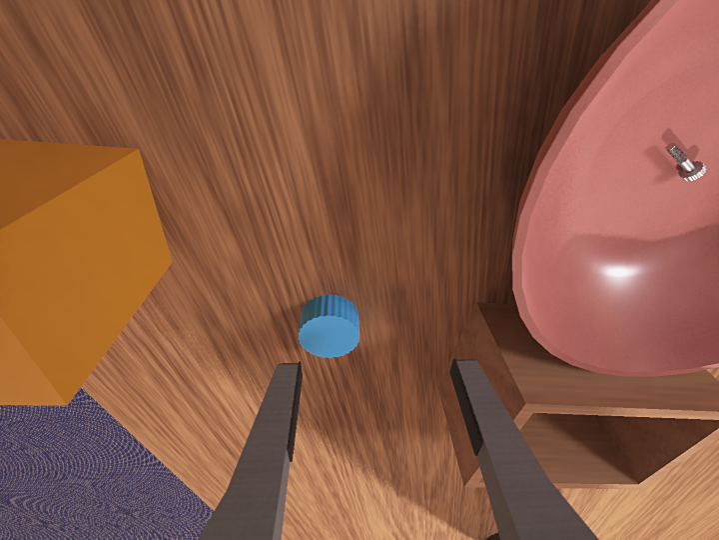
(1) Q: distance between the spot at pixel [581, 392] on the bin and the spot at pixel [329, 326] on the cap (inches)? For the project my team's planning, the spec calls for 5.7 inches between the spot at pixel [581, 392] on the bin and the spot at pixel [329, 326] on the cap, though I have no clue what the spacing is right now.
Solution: 4.2 inches
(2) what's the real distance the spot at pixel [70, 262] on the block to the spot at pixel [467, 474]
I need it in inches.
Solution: 7.2 inches
